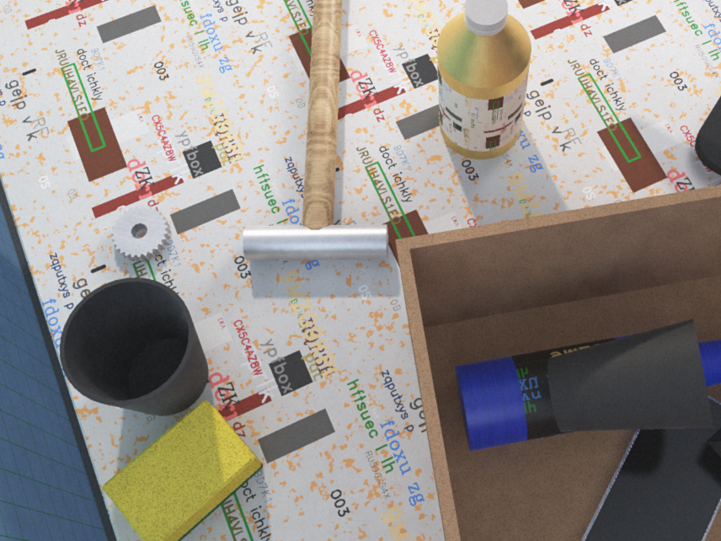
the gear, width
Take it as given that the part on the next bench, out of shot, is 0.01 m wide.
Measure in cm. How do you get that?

Depth ≈ 75.5 cm
Edge pixels: (120, 253), (161, 213)
Apparent size = √((161 - 120)² + (253 - 213)²) = 57 px
Focal length ≈ 960 px
Real size = depth · apparent size / focal length = 75.5 · 57 / 960 = 4.5 cm
